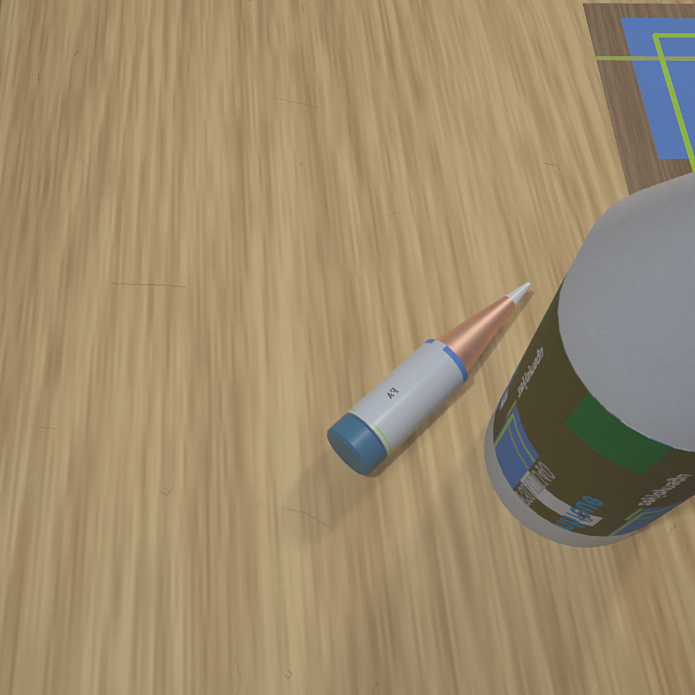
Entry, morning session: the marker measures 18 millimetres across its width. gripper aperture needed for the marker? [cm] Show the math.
Real size = 1.8 cm (given)
Answer: 1.8 cm
